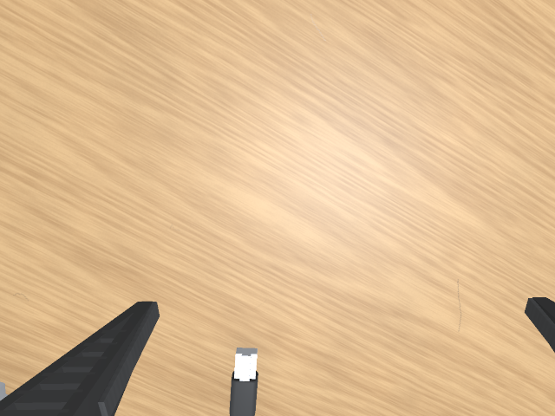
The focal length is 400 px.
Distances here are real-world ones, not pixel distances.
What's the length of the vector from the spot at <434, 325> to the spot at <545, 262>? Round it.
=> 8 cm
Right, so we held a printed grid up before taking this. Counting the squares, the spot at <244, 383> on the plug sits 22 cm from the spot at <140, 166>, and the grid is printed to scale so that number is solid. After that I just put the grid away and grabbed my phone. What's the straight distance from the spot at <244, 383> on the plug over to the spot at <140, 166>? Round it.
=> 22 cm
